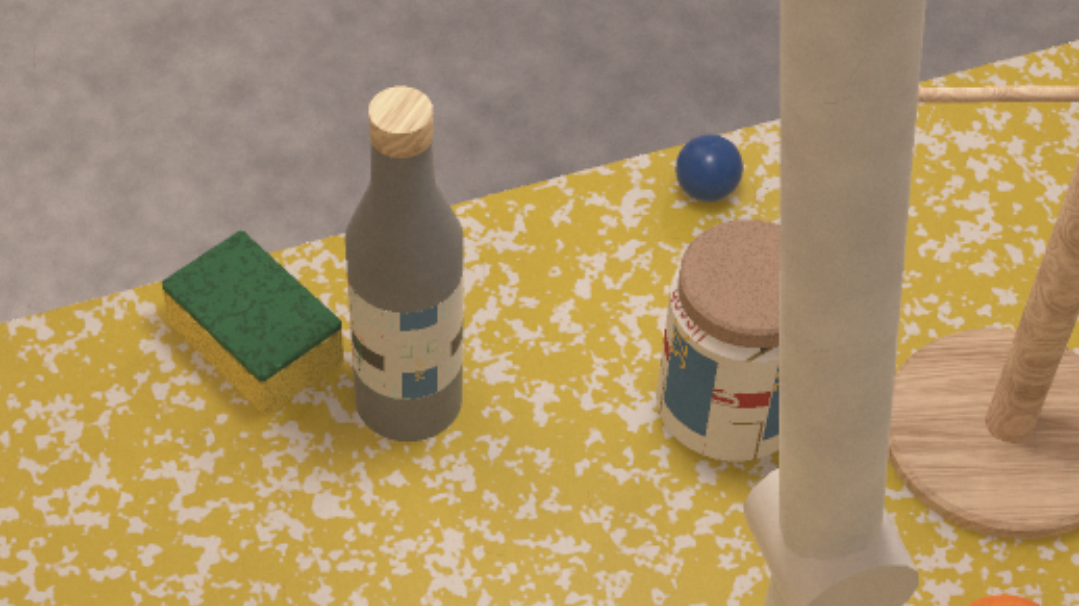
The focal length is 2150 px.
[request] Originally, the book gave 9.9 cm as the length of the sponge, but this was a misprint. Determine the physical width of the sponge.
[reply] approx. 6.6 cm
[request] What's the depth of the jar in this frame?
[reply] approx. 109.2 cm
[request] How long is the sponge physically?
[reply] approx. 9.6 cm
